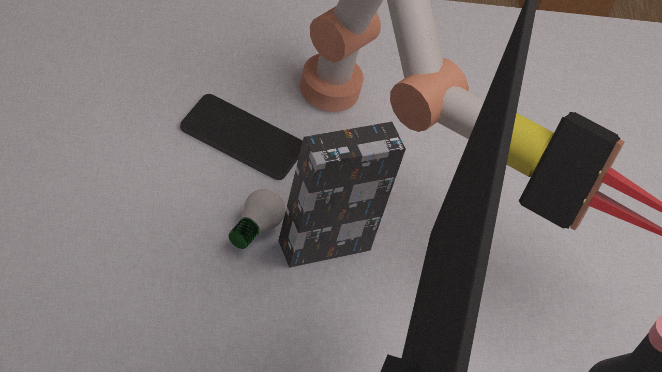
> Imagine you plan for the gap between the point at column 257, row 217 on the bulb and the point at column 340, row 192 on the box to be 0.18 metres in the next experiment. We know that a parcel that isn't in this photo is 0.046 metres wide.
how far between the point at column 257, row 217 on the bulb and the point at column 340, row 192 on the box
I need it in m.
~0.12 metres.
